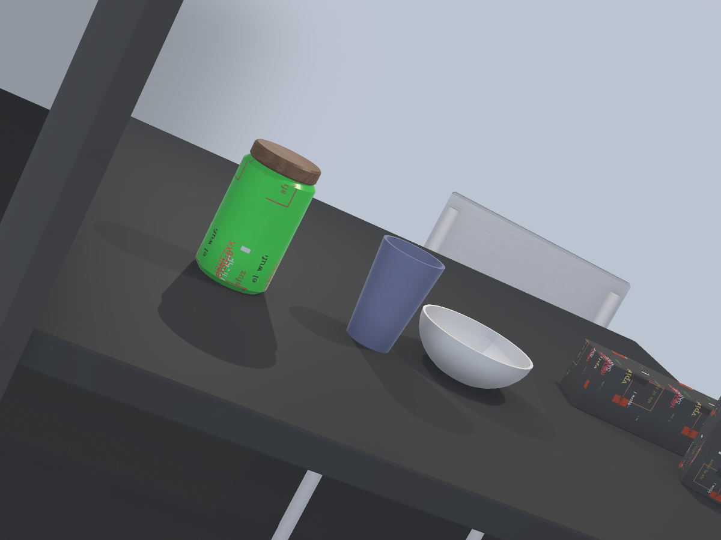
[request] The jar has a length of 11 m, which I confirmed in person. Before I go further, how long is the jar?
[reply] That 11 m doesn't fit this picture. I'd estimate 0.145 m.
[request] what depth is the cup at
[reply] 1.114 m
